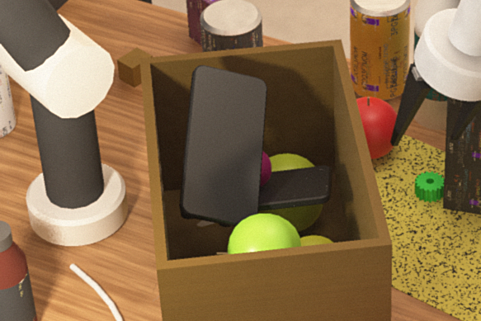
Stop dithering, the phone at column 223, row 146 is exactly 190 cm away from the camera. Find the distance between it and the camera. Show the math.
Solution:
Depth = 190.0 cm (from the question)
So the depth is 190.0 cm.
